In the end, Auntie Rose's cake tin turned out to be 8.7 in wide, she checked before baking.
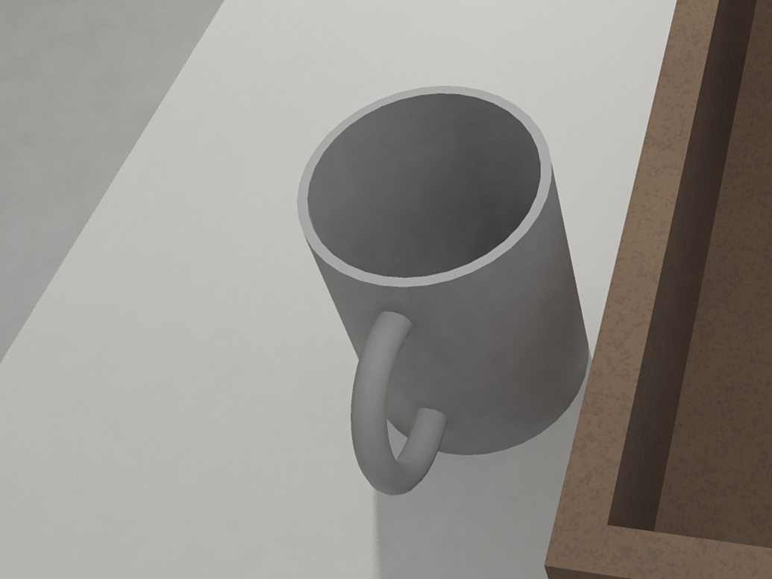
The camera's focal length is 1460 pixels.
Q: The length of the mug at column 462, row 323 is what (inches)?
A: about 4.5 in
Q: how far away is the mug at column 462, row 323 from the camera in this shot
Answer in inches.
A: about 15.9 in
